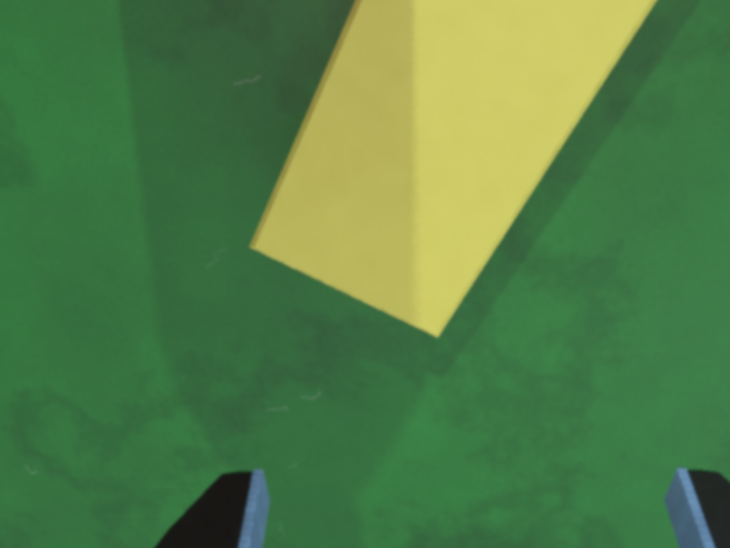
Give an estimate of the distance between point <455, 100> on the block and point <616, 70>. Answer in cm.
~4.6 centimetres.

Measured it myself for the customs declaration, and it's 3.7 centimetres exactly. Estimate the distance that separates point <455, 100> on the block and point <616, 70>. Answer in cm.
3.7 centimetres.

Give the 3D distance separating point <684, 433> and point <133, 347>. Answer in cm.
~13.1 centimetres.

